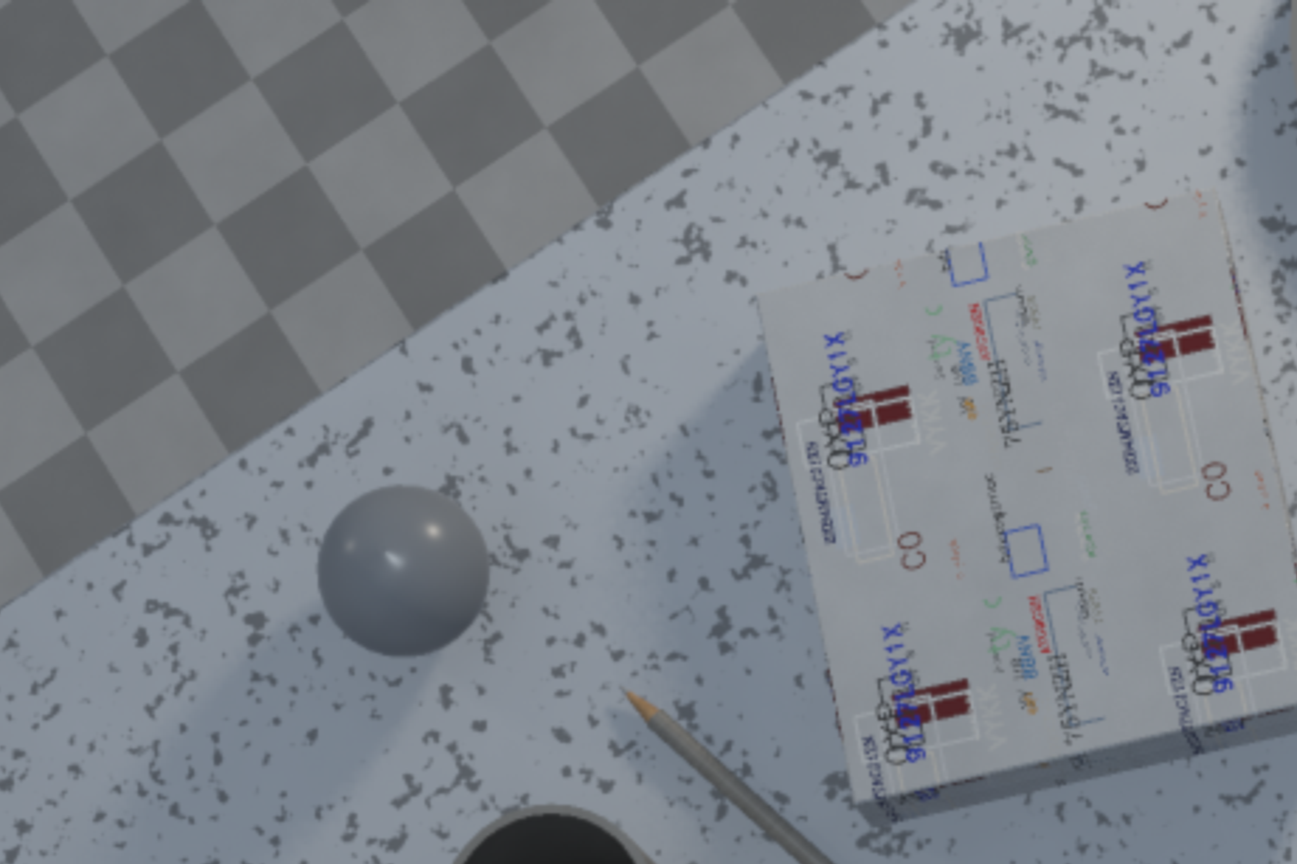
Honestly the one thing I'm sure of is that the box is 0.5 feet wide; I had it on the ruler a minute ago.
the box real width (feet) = 0.5
